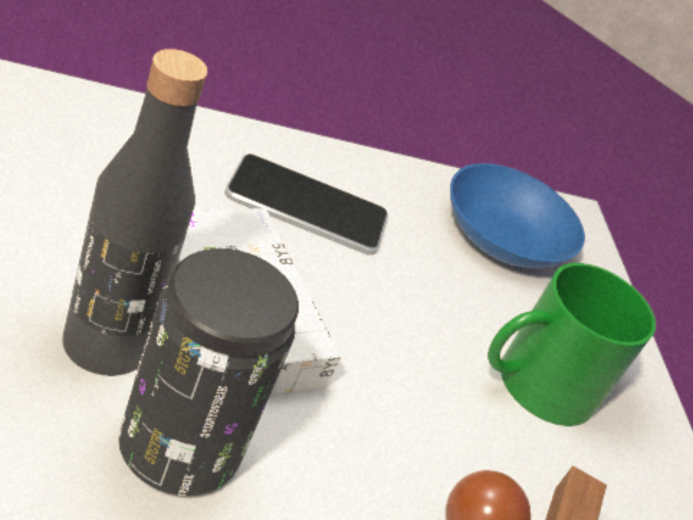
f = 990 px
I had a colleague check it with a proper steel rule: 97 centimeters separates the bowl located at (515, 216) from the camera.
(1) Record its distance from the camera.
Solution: The range from the camera to the bowl located at (515, 216) is 97 centimeters.
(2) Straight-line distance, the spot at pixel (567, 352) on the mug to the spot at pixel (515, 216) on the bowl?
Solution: The straight-line distance between the spot at pixel (567, 352) on the mug and the spot at pixel (515, 216) on the bowl is 26 centimeters.
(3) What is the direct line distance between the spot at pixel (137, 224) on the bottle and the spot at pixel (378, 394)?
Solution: The Euclidean distance from the spot at pixel (137, 224) on the bottle to the spot at pixel (378, 394) measures 24.5 centimeters.
